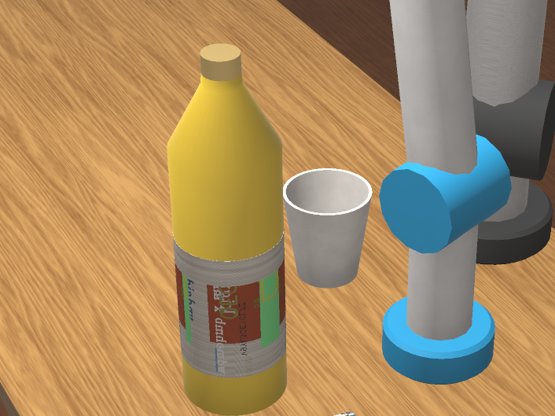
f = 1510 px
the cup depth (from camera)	1.365 metres.
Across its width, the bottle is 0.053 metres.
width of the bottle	0.053 metres.
